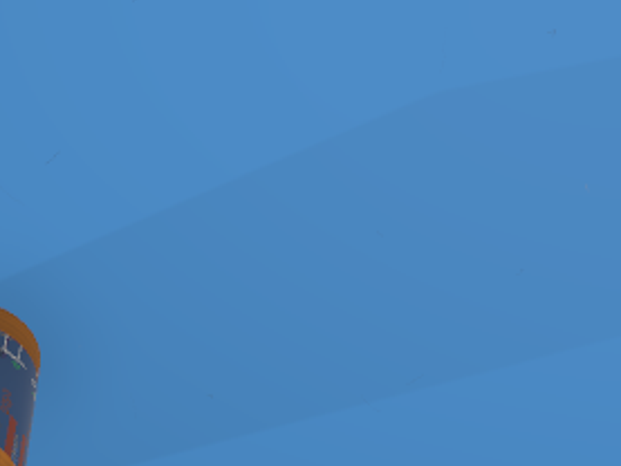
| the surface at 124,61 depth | 0.253 meters. |
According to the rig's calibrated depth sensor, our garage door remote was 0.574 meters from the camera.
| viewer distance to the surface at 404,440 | 0.355 meters. |
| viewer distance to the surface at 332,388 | 0.333 meters. |
